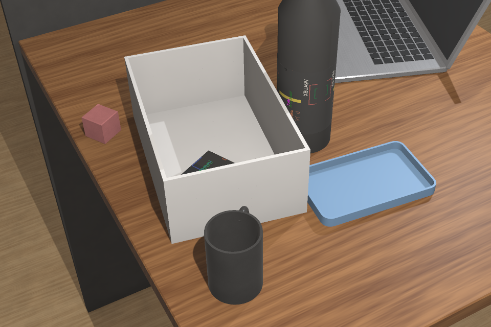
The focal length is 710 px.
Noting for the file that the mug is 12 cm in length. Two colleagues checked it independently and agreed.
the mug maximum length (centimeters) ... 12
